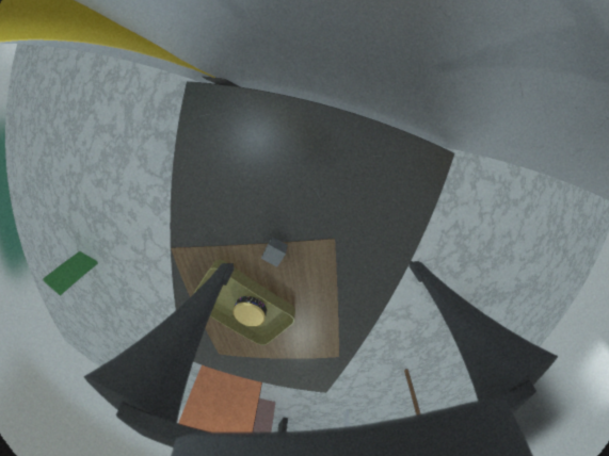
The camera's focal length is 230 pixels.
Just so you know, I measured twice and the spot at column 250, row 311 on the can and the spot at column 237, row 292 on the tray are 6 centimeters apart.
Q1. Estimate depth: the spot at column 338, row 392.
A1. 223 centimeters.

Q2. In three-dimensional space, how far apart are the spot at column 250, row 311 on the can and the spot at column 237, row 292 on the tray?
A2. 6 centimeters.

